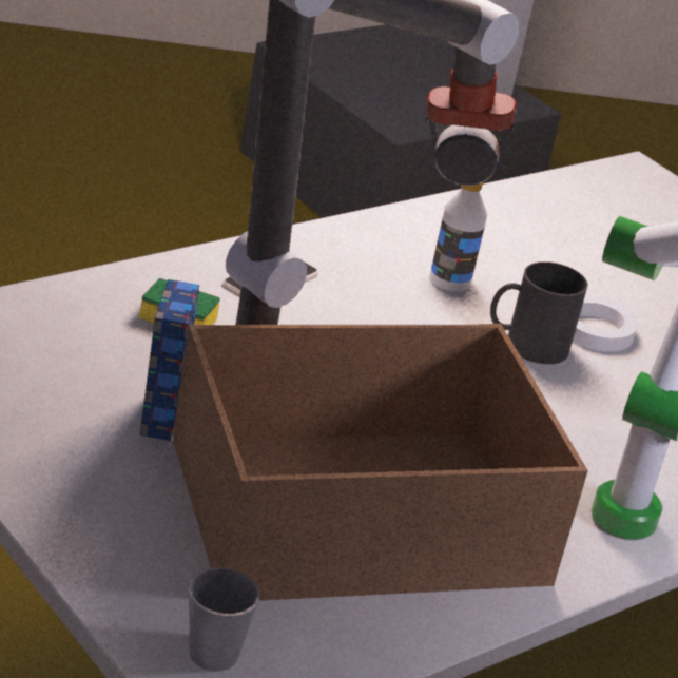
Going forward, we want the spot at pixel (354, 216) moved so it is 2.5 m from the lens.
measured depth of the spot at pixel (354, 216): 2.76 m
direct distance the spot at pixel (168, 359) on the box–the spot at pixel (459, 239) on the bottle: 0.61 m
